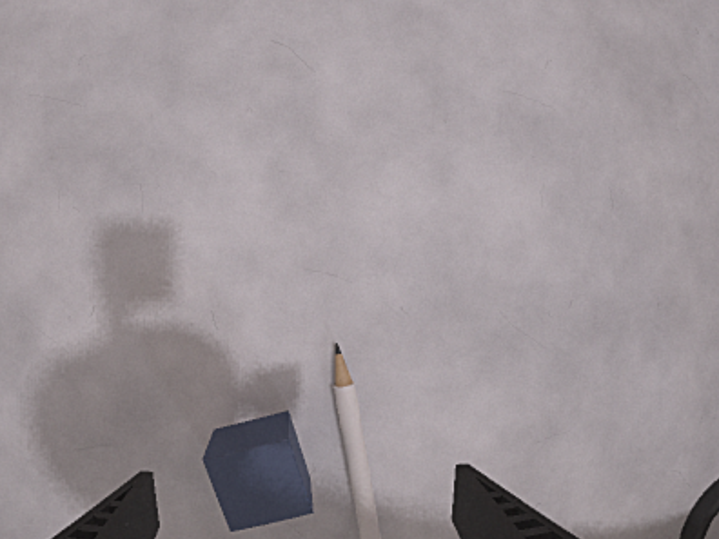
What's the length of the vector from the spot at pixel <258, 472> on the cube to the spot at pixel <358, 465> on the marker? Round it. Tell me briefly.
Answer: approx 6 centimeters
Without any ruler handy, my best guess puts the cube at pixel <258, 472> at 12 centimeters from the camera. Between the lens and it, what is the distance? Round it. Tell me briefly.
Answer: Roughly 25 centimeters from the viewpoint.
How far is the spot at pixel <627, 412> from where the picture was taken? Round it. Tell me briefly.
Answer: The camera is 32 centimeters from the spot at pixel <627, 412>.
